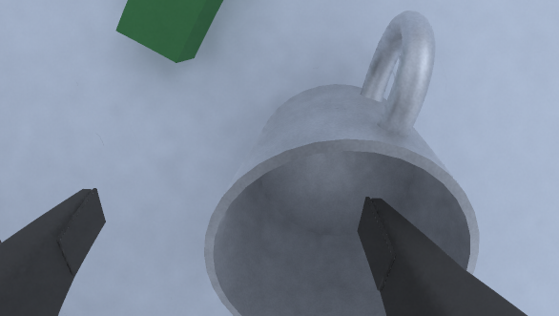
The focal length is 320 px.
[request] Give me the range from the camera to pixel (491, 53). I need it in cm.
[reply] 13.3cm
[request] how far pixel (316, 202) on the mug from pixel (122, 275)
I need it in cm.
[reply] 17cm
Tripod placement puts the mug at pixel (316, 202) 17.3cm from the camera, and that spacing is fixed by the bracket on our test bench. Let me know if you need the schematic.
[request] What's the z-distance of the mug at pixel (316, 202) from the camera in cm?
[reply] 17.3cm
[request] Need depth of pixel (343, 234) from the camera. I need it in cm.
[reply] 17.8cm
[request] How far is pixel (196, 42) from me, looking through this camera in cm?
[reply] 14.4cm
